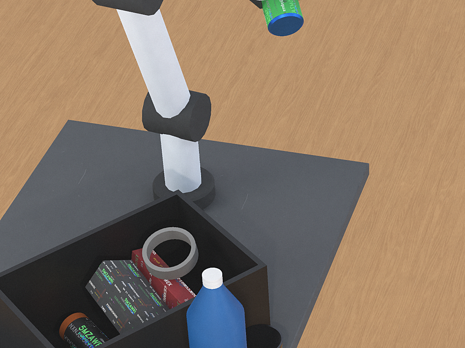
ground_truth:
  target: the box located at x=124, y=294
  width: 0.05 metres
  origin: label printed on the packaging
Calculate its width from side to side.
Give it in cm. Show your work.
Actual size = 5.0 cm (from the question)
Answer: 5.0 cm
